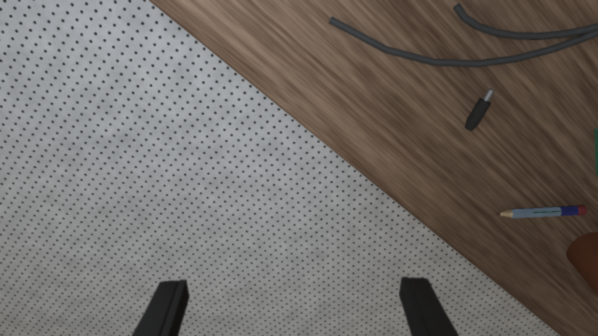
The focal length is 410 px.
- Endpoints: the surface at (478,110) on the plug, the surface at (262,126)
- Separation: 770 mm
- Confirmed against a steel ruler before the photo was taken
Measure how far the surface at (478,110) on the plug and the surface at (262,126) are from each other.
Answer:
770 mm, as you mentioned.
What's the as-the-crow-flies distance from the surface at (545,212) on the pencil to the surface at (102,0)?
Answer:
I get 951 mm.
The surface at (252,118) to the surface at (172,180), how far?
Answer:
306 mm
